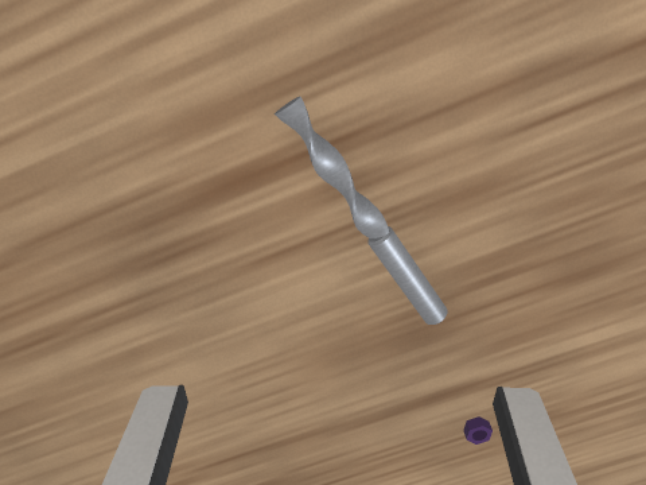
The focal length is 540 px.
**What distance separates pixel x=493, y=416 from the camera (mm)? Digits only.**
215

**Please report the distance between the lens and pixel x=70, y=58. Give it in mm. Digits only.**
141

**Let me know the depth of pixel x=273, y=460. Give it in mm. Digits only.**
223

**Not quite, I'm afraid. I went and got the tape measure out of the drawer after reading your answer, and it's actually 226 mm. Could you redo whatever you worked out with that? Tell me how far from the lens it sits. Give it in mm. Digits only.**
226

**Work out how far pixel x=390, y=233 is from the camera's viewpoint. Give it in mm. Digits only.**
166

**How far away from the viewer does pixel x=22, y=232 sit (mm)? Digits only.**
169

